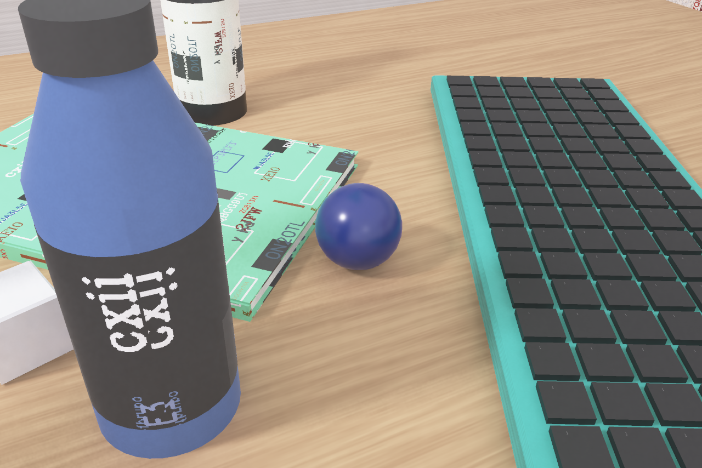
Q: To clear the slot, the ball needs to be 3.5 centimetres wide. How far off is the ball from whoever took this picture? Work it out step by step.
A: Real span ~ 3.8 cm
Edges: (315, 226), (402, 226)
Apparent span = 402 - 315 = 87 px
Focal length ~ 650 px
Distance from the camera = focal length * real span / apparent span = 650 * 3.8 / 87 = 28.4 cm
